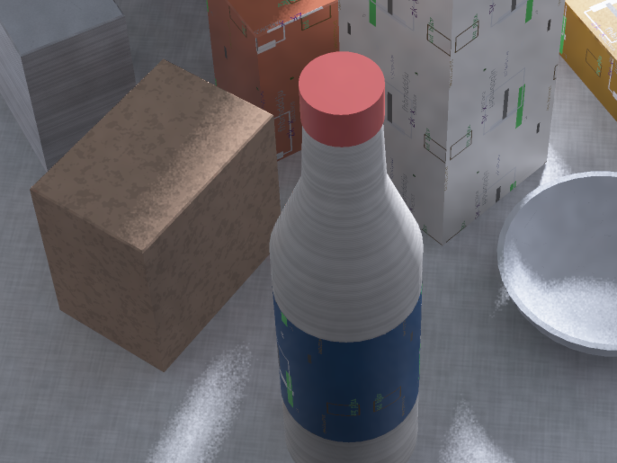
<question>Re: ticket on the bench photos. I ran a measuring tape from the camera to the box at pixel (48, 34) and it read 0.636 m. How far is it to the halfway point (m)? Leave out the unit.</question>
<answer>0.318</answer>
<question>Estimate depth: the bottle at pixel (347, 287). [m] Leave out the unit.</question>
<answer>0.505</answer>
